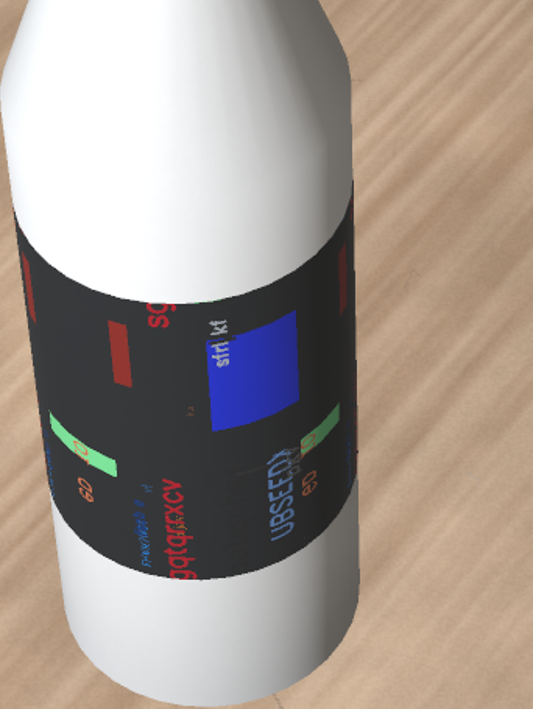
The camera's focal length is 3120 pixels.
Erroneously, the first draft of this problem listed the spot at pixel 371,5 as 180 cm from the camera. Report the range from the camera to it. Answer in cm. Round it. 75 cm
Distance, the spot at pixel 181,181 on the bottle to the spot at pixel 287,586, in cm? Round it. 11 cm
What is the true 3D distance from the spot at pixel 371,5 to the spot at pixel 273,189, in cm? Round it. 24 cm
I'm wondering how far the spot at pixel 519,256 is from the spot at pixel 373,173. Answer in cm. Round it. 4 cm
